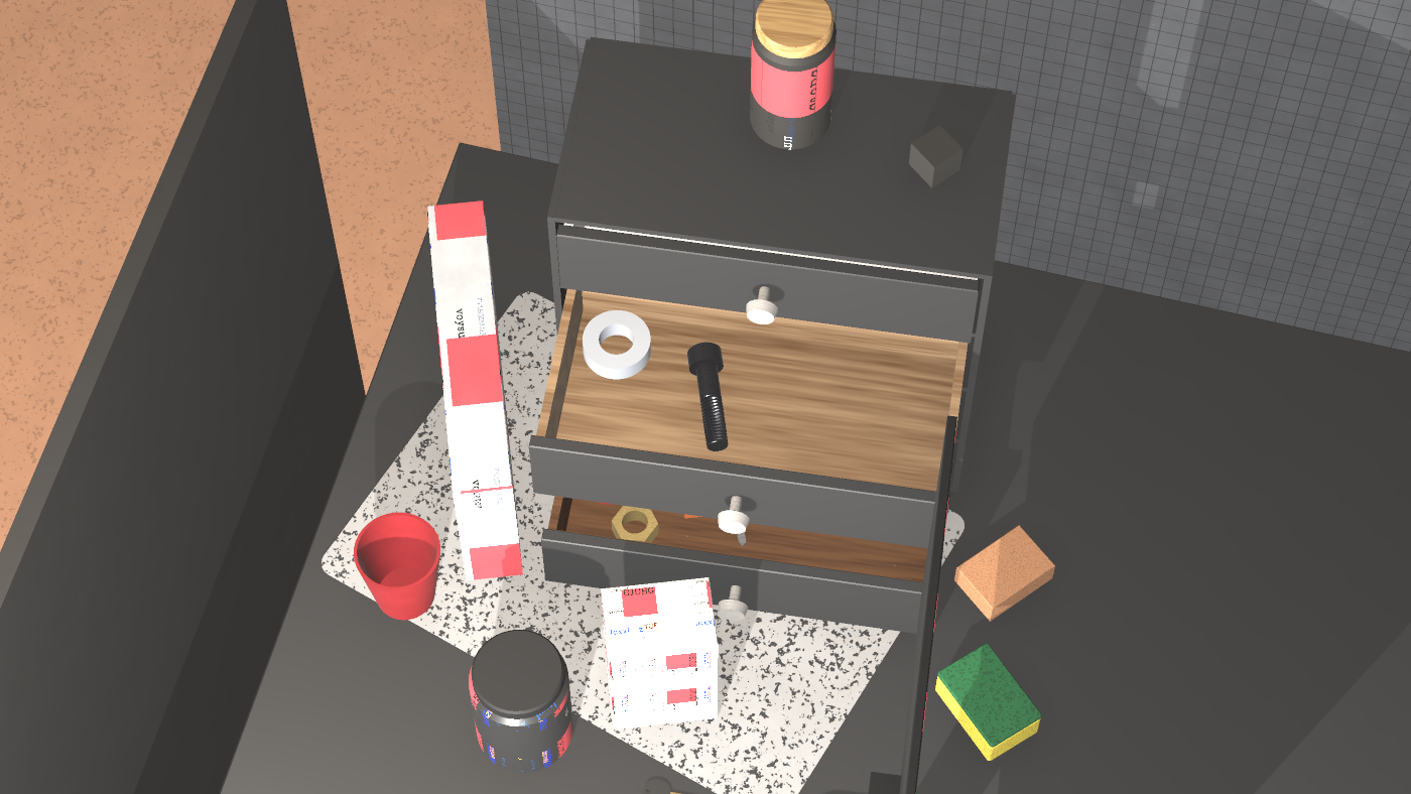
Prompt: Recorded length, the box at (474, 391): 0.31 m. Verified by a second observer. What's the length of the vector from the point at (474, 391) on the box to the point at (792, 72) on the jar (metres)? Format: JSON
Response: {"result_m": 0.39}

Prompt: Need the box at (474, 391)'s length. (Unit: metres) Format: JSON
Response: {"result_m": 0.31}

